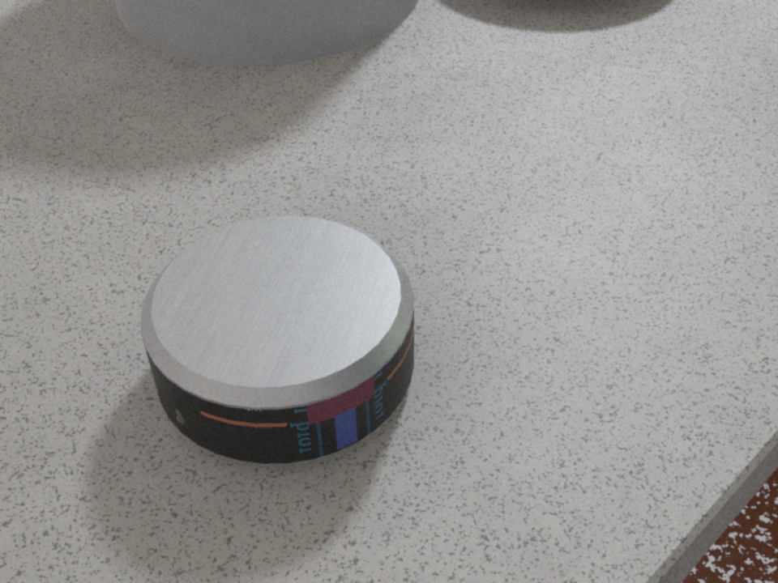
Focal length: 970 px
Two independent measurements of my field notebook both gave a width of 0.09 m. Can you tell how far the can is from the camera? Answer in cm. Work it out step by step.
True size ≈ 8.1 cm
Edge pixels: (143, 340), (413, 340)
Apparent size = 413 - 143 = 270 px
Depth = focal length × true size / apparent size = 970 × 8.1 / 270 = 29.1 cm
